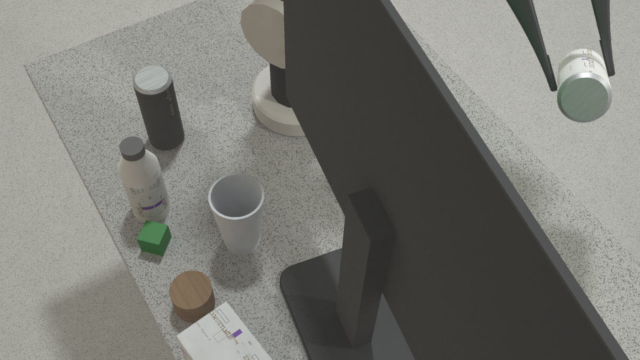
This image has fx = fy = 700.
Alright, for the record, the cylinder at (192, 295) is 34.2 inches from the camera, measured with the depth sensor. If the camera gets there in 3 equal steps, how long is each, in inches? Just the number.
11.4

